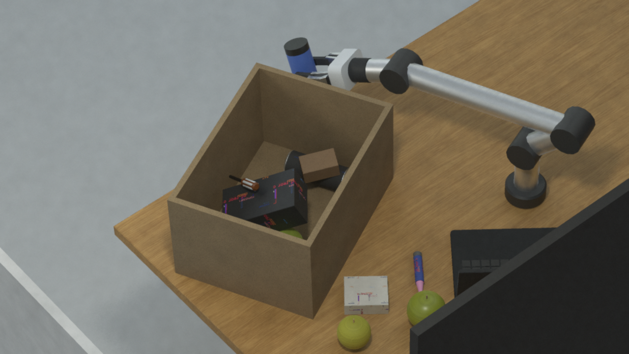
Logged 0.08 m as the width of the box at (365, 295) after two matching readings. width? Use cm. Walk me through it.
True size = 8.0 cm (as stated)
So the width is 8.0 cm.
